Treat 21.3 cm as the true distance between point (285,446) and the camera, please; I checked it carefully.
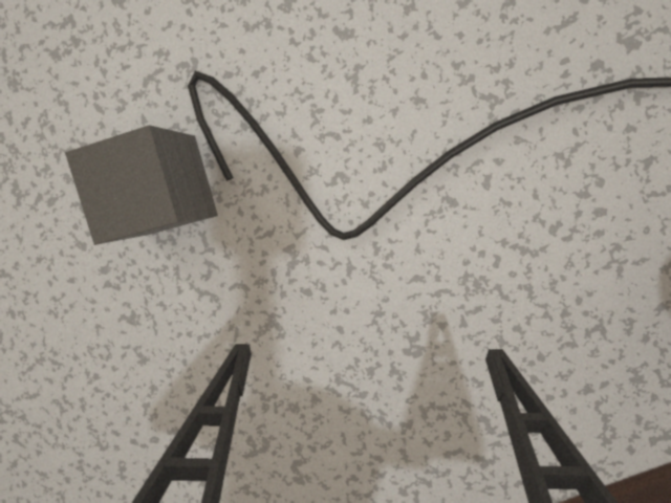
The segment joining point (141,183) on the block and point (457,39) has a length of 13.3 cm.
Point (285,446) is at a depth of 21.3 cm.
